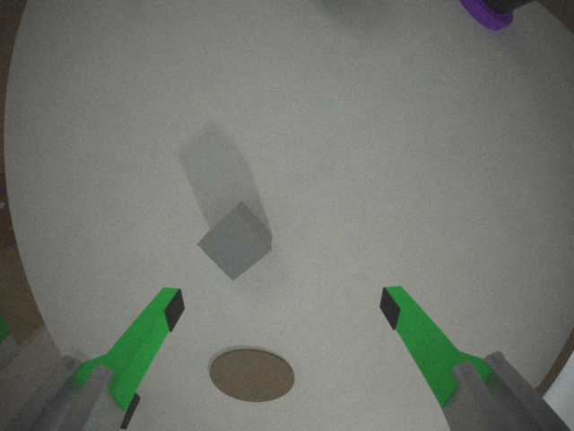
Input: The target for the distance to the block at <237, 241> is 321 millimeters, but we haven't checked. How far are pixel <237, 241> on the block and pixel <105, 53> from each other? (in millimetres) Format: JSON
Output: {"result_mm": 224}
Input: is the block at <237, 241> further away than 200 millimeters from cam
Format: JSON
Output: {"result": false}
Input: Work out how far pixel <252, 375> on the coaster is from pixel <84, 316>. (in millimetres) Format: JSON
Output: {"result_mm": 222}
